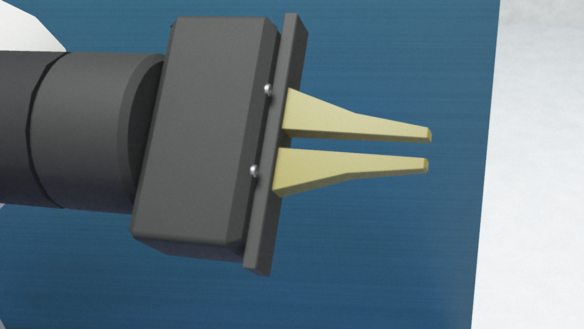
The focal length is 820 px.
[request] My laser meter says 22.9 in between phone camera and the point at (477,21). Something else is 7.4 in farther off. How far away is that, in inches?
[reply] 30.3
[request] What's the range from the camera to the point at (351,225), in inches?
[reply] 26.8
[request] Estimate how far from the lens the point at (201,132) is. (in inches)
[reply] 12.8
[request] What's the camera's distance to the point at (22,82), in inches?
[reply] 13.3
